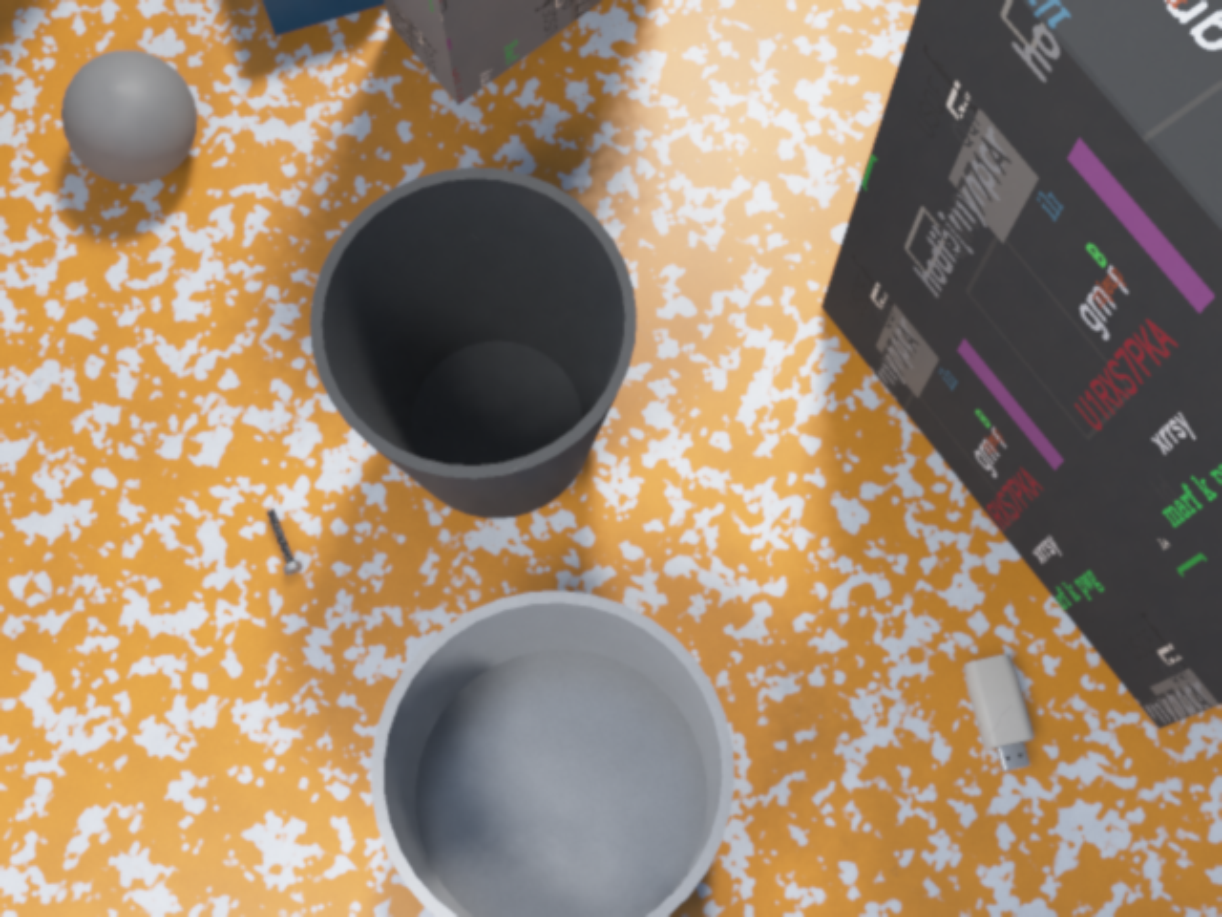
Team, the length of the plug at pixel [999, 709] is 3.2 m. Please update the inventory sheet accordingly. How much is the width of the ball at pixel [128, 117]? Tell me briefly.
Somewhere near 3.8 centimetres.

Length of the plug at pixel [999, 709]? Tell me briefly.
3.2 m can't be right. It looks like about 3.2 centimetres.

